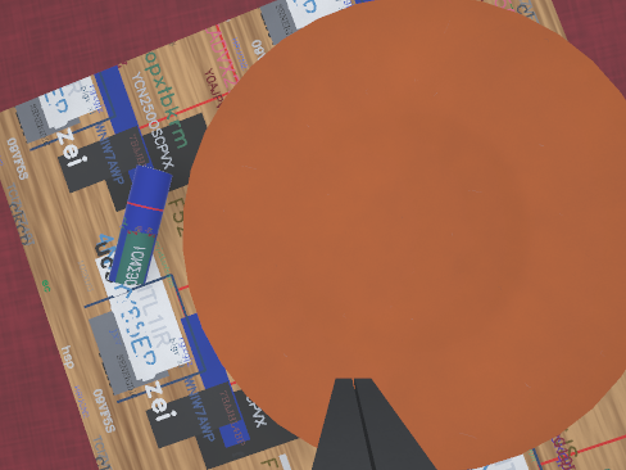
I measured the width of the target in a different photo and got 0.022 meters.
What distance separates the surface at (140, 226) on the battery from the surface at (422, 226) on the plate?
Around 0.156 meters.
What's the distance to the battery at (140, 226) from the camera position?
Around 0.156 meters.
